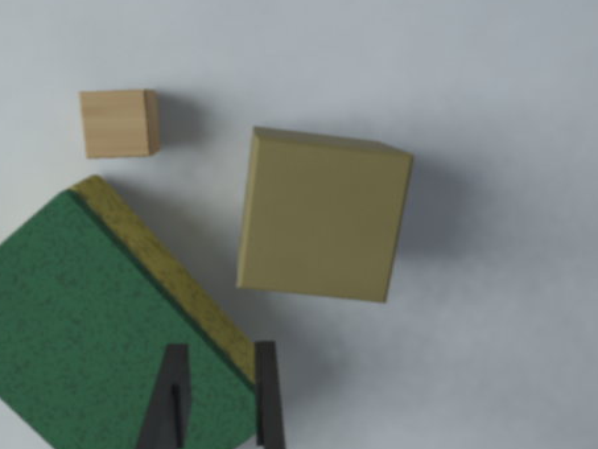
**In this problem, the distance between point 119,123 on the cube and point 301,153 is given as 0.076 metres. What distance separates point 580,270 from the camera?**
0.274 metres.

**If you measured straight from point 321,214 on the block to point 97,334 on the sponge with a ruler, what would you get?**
0.101 metres.

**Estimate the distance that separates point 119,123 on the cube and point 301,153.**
0.076 metres.

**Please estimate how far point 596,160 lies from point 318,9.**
0.144 metres.

